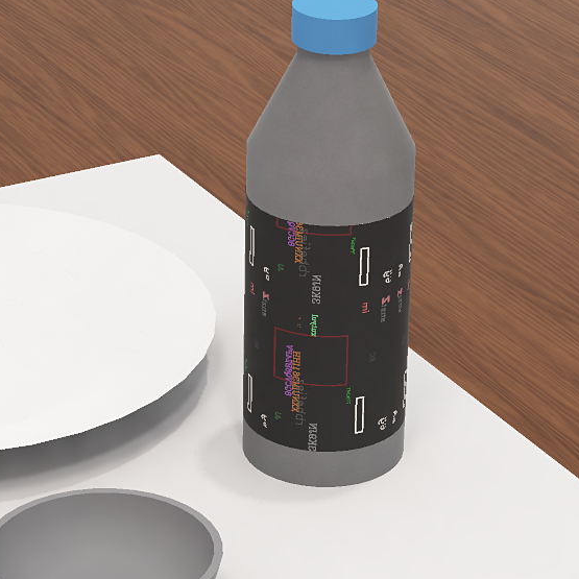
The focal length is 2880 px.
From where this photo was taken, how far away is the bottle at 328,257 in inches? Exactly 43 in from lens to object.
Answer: 43 in
